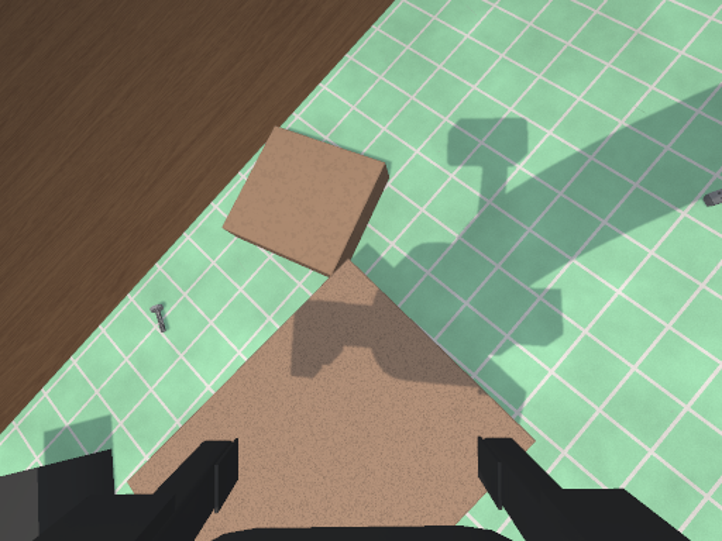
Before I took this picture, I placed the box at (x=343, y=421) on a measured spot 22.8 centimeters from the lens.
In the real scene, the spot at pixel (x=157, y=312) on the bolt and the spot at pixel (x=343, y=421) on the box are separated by 18.2 centimeters, point to point.
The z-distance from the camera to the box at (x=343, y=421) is 22.8 centimeters.
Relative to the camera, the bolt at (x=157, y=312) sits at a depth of 31.7 centimeters.
